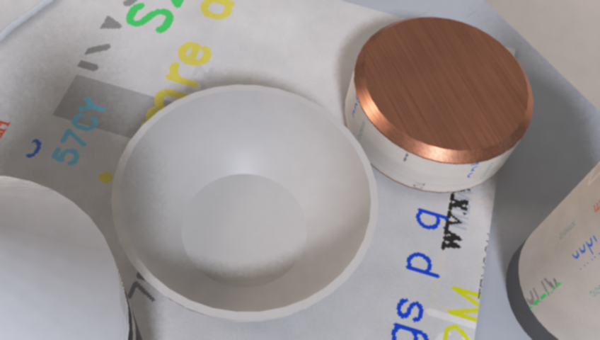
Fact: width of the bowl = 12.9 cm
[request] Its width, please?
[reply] 12.9 cm.
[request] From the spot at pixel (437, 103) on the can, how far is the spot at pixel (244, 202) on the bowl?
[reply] 12.1 cm.
